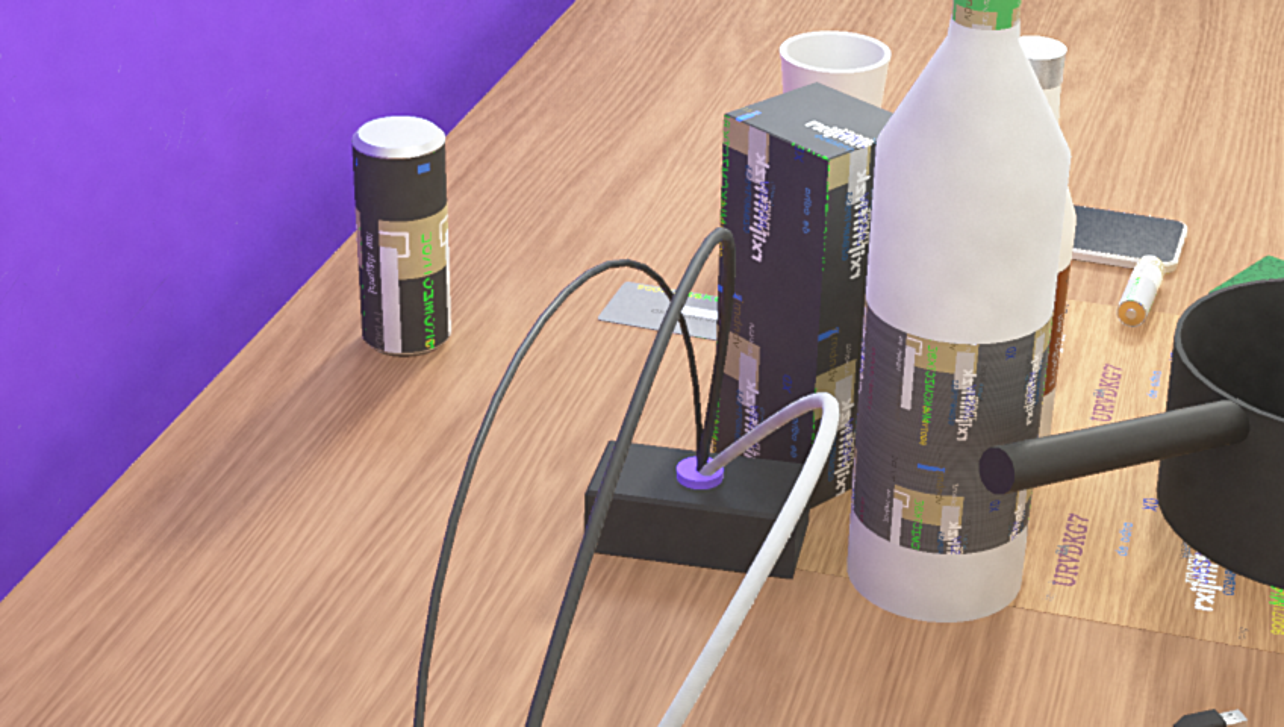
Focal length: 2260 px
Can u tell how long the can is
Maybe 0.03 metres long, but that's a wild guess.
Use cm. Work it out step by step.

Depth: about 130.7 cm
Edge pixels: (396, 116), (409, 357)
Apparent size = sqrt((409 - 396)^2 + (357 - 116)^2) = 241 px
Physical size = depth * apparent size / focal length = 130.7 * 241 / 2260 = 13.9 cm
